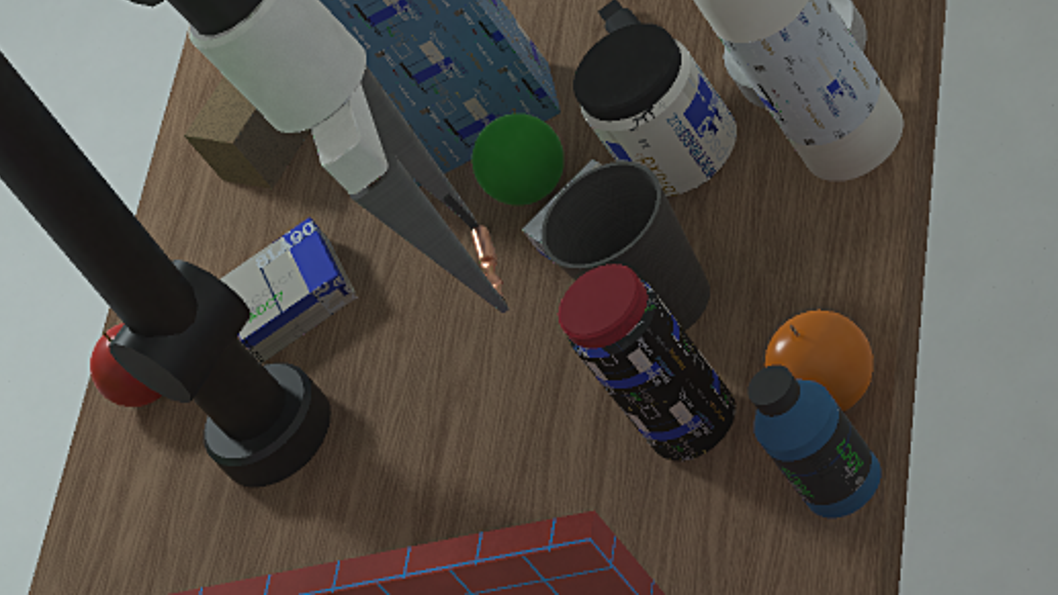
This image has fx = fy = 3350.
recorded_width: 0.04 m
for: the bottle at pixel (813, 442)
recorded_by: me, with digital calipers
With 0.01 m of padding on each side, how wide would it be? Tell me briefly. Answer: That would be 0.06 m.
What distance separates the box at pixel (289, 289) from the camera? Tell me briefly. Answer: The camera is 1.84 m from the box at pixel (289, 289).
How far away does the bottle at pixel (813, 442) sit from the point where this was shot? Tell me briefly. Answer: The camera is 1.55 m from the bottle at pixel (813, 442).
